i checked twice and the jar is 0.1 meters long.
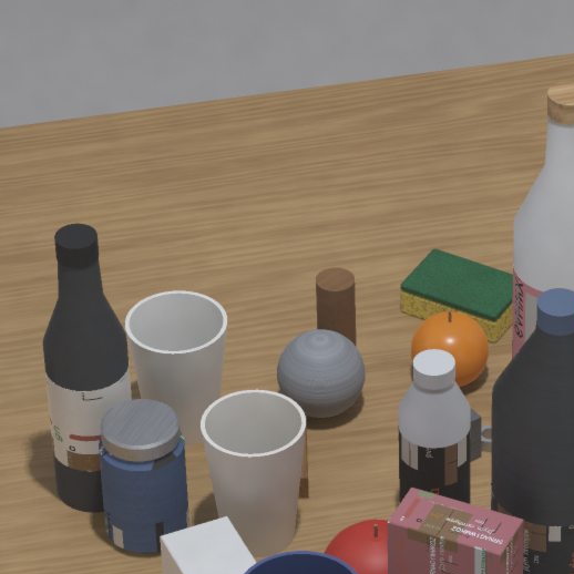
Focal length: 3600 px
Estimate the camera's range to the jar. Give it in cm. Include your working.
Actual size ~ 10.0 cm (given)
Edges: (138, 399), (148, 551)
Apparent size = sqrt((148 - 138)**2 + (551 - 399)**2) = 152 px
Distance = focal length * actual size / apparent size = 3600 * 10.0 / 152 = 236.8 cm
